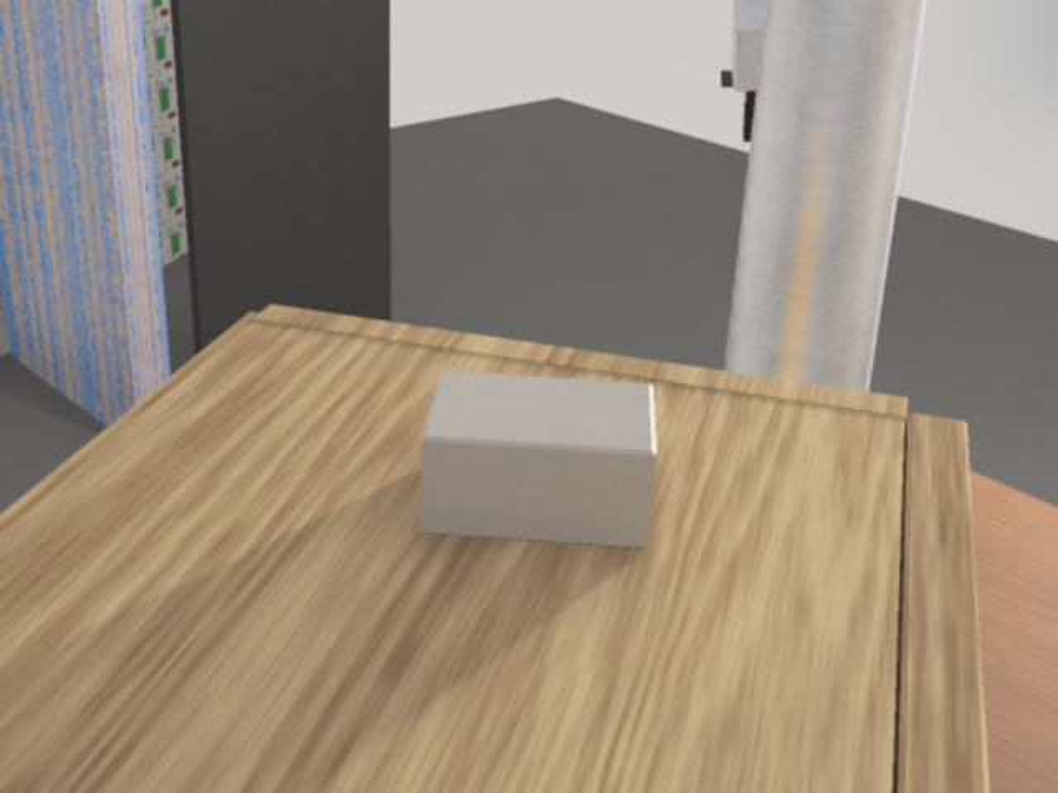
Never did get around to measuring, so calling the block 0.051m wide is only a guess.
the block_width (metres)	0.045
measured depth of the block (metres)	0.26
